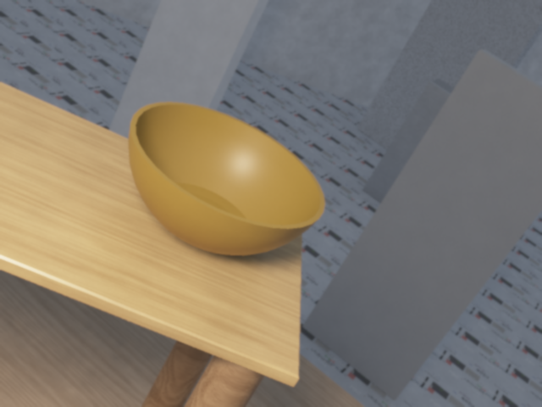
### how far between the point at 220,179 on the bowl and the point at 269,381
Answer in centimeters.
Roughly 34 centimetres.

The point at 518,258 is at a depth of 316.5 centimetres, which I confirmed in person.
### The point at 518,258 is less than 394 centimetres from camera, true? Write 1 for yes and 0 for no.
1

